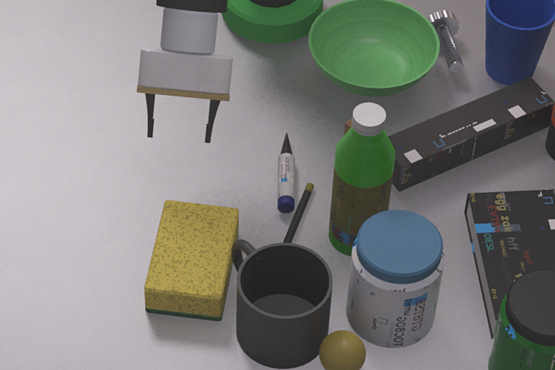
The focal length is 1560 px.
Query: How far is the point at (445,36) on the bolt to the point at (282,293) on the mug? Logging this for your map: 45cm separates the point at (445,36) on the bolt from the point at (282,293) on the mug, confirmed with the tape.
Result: Using the given value, 45cm.
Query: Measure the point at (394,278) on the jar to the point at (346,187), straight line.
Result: Straight line: 14cm.
